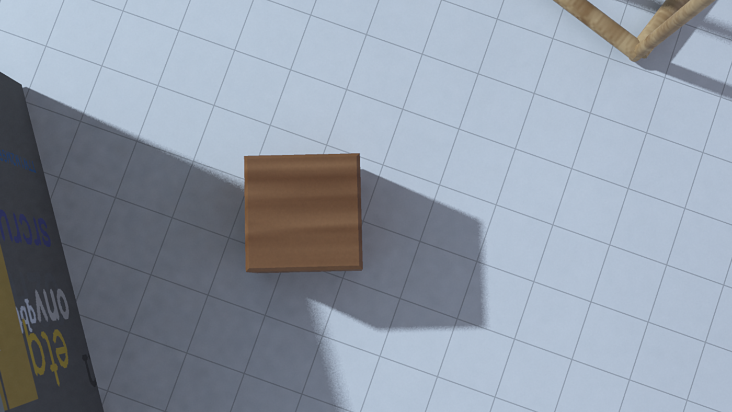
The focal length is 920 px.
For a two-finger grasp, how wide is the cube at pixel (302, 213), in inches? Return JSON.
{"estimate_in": 1.1}
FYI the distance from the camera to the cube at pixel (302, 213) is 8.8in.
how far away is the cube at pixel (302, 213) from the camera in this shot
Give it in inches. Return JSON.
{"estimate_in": 8.8}
